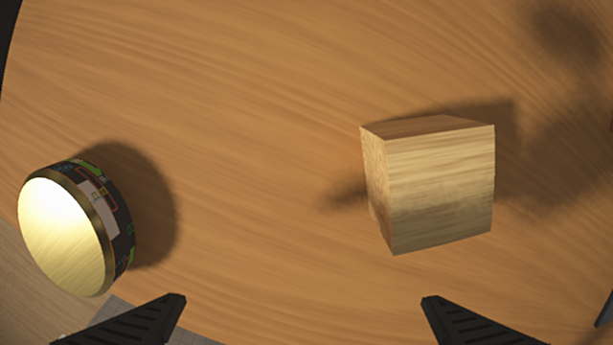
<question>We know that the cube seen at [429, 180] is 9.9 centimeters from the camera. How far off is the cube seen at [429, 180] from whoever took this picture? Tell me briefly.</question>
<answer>The camera is separated from the cube seen at [429, 180] by 9.9 centimeters.</answer>
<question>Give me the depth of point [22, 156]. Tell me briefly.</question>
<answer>Point [22, 156] is at a depth of 13.9 centimeters.</answer>
